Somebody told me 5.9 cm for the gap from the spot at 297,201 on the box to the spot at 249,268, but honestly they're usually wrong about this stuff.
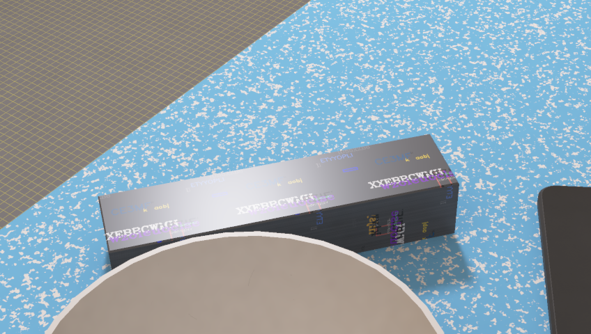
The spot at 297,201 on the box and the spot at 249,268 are 5.3 cm apart.
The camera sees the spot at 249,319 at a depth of 52.5 cm.
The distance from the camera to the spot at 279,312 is 52.5 cm.
